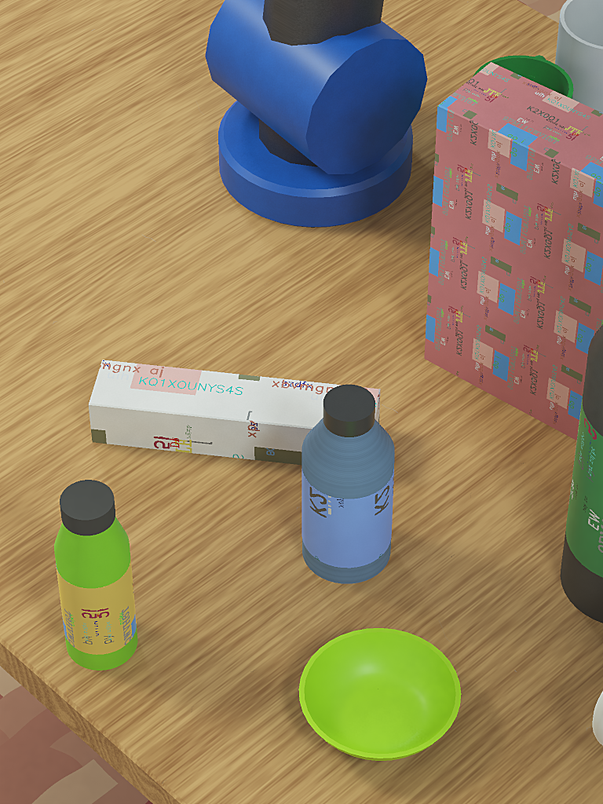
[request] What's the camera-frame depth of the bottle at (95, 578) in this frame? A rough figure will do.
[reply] 123 cm.
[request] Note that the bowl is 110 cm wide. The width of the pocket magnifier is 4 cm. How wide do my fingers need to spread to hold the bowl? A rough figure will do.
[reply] Roughly 9 cm. The 110 cm figure must have the wrong number or unit.
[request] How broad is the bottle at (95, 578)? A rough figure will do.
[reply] 4 cm.
